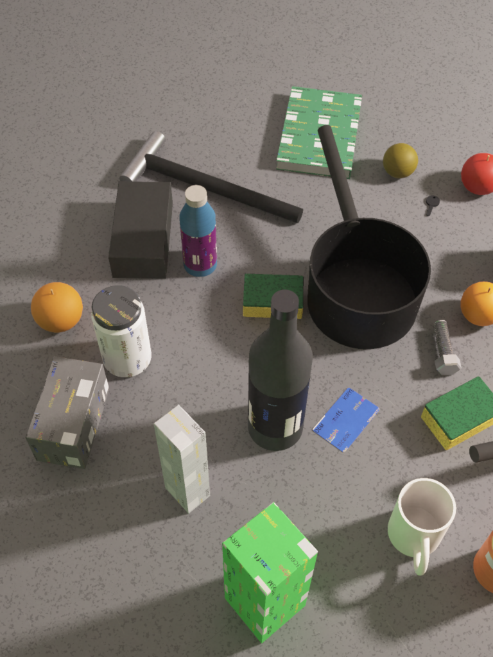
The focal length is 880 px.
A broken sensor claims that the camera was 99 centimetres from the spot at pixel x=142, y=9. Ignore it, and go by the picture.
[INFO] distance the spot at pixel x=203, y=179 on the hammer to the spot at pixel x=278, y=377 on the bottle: 50 centimetres.
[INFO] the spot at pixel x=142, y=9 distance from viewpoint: 168 centimetres.
